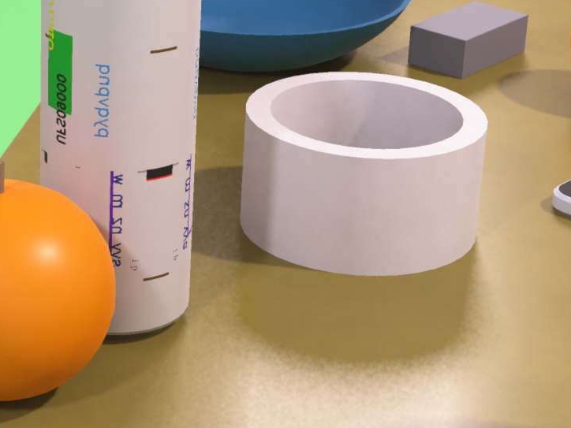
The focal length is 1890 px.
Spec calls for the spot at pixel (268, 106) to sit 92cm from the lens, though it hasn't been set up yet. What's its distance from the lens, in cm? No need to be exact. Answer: 74cm
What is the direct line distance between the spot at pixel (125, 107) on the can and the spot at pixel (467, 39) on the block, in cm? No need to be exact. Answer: 34cm
